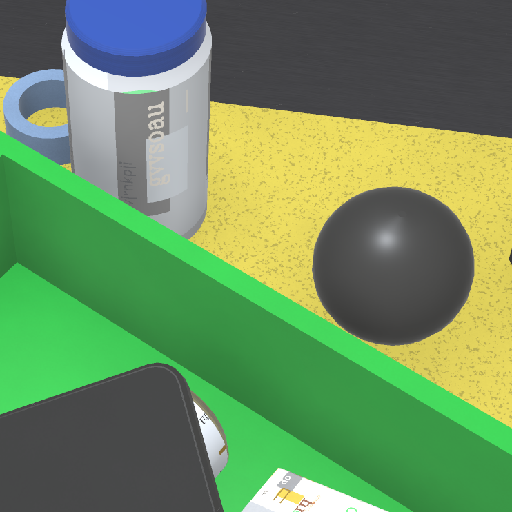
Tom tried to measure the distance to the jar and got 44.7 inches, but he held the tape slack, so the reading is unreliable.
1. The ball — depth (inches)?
It's roughly 22.7 inches from the lens.
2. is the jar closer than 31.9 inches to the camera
Yes
